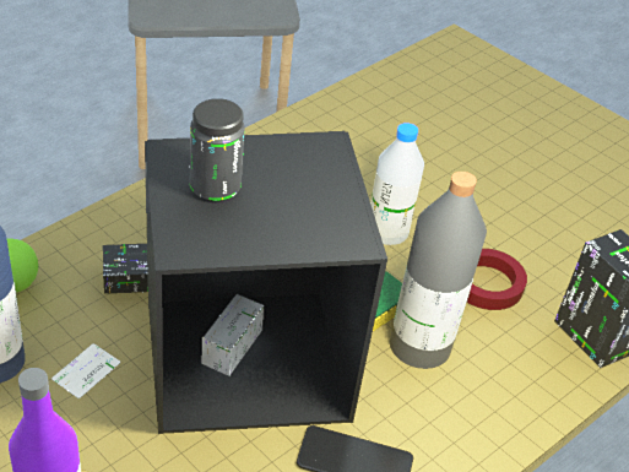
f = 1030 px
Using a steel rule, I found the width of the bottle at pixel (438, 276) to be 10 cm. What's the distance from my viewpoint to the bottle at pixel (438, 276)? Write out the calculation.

Physical size = 10.0 cm (as stated)
Endpoints: (409, 260), (473, 278)
Apparent size = √((473 − 409)² + (278 − 260)²) = 66 px
Distance from the camera = focal length × physical size / apparent size = 1030 × 10.0 / 66 = 156.1 cm
